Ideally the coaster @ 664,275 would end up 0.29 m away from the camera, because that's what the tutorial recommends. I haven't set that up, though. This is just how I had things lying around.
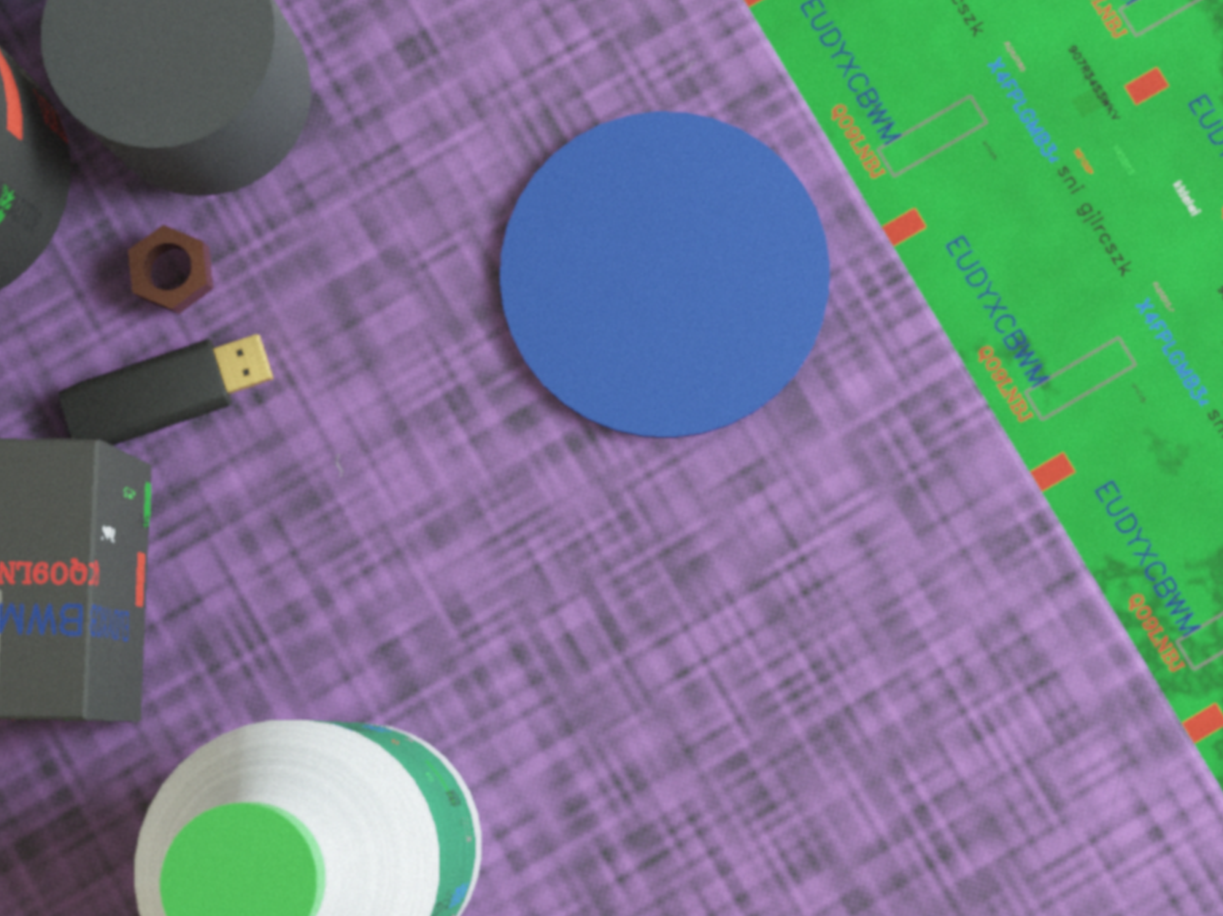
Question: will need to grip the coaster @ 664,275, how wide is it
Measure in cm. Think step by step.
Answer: Distance: about 74.5 cm
Edges: (501, 274), (828, 274)
Apparent size = 828 - 501 = 327 px
Focal length: about 2880 px
Real size = distance * apparent size / focal length = 74.5 * 327 / 2880 = 8.5 cm
